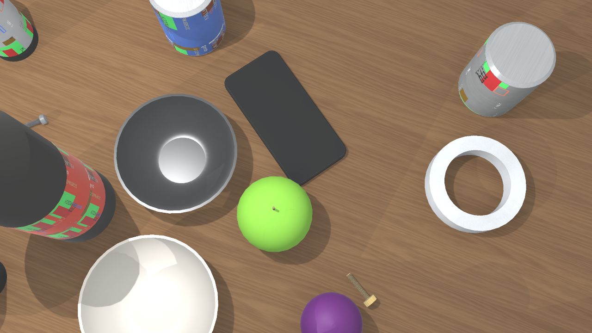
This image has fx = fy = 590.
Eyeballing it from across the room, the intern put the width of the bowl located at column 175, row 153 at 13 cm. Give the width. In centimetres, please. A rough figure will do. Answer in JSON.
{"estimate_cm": 14}
